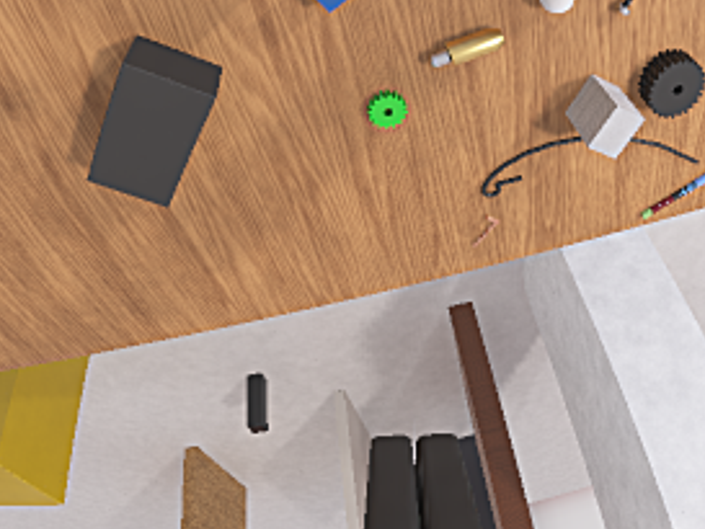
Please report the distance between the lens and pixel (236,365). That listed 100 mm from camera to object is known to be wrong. Looks like 2324 mm.
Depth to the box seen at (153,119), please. It's about 349 mm away.
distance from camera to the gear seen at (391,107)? Maybe 399 mm.
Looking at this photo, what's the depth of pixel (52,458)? Roughly 1415 mm from the viewpoint.
